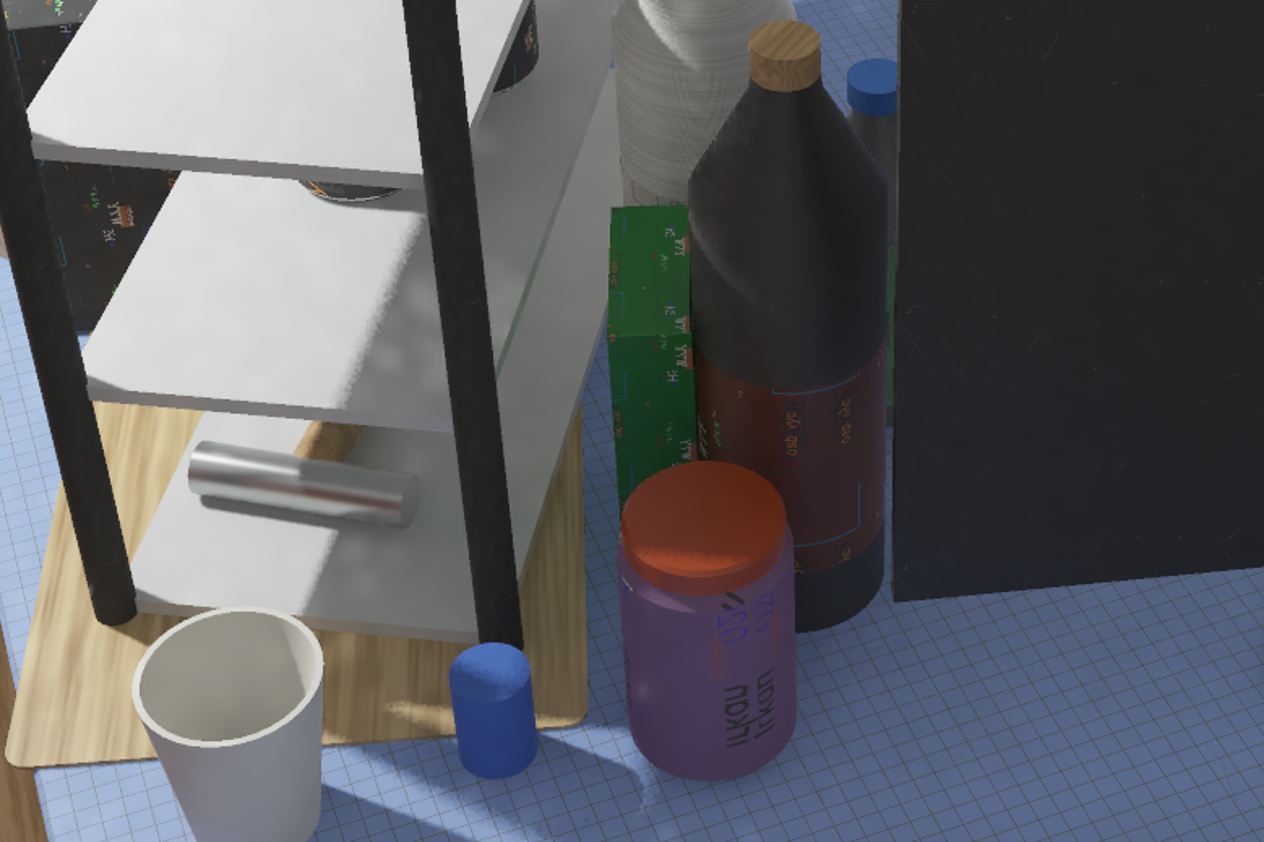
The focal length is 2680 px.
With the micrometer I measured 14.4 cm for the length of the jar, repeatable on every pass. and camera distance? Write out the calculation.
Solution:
True size = 14.4 cm, as given
Endpoints: (703, 461), (709, 779)
Size in the image = √((709 − 703)² + (779 − 461)²) = 318 px
Depth = focal length × true size / size in the image = 2680 × 14.4 / 318 = 121.4 cm
